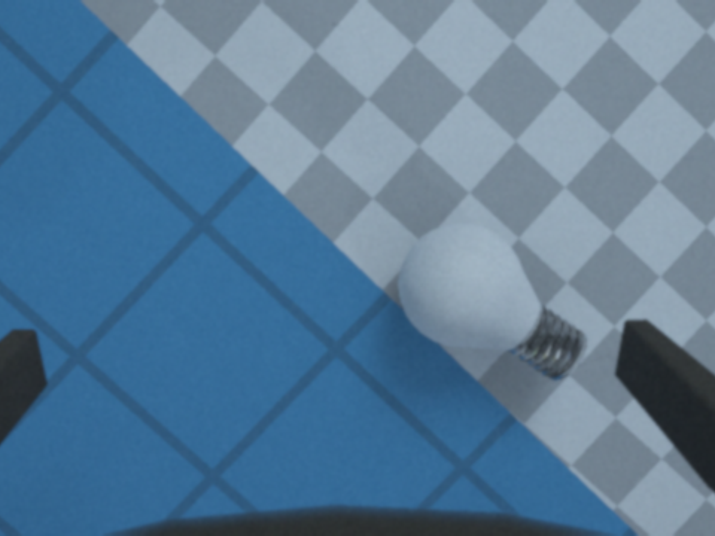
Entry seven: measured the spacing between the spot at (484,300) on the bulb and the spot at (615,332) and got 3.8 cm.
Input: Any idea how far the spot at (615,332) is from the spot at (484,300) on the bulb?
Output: 3.8 cm
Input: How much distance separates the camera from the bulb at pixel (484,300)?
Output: 9.3 cm
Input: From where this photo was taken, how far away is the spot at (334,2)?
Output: 10.7 cm
